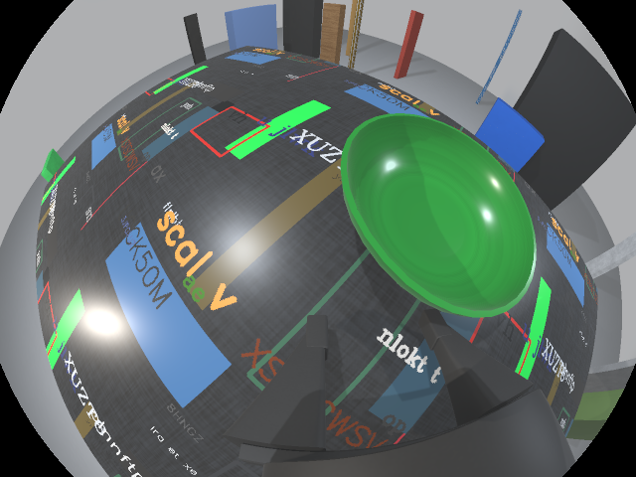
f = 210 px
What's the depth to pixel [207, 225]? 4.9in
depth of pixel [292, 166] 5.9in
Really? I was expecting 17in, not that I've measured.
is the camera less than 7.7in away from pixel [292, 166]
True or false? true
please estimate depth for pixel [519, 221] 4.1in
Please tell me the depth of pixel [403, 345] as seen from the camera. 3.9in
